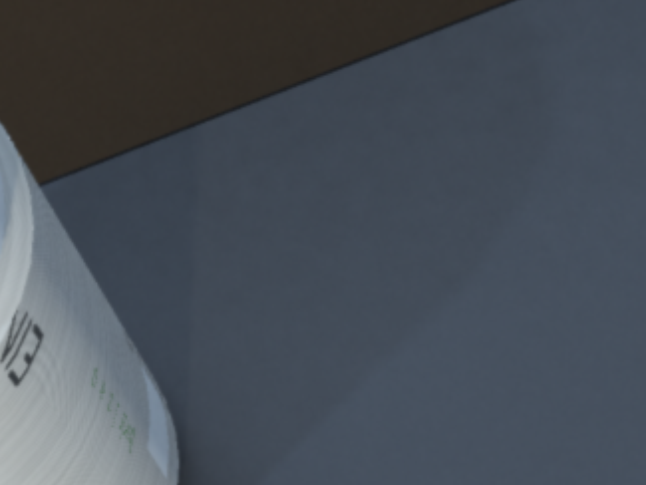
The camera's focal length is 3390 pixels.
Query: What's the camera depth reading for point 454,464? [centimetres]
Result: 68.7
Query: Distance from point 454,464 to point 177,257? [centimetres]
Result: 7.7
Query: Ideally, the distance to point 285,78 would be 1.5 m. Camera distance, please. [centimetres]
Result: 139.9
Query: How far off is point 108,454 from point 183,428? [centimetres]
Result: 6.1
